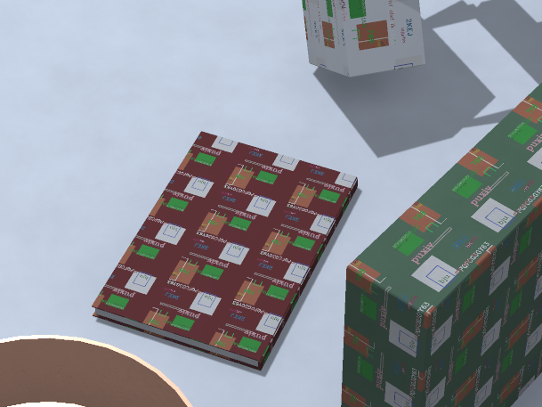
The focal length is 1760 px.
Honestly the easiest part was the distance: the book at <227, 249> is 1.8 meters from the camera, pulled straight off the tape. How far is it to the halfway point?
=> 0.9 meters.
